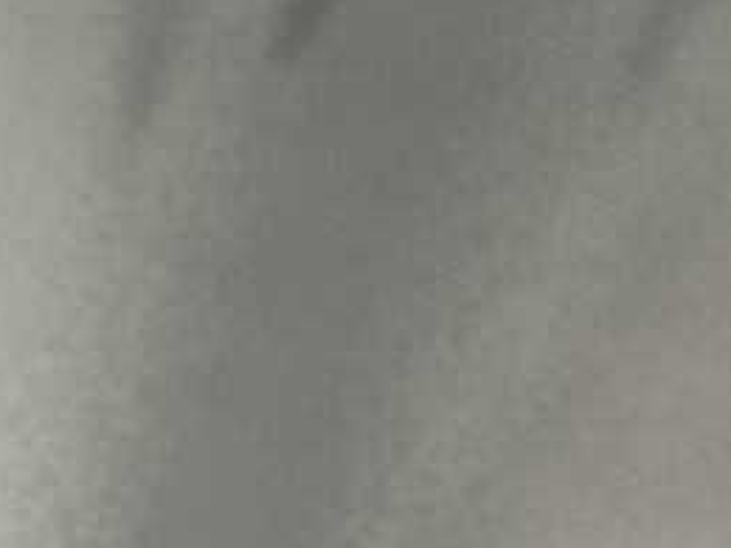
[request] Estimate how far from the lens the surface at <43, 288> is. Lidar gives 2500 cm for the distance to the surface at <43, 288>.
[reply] I think there's been a mix-up: it looks like 24.6 cm, not 2500 cm.
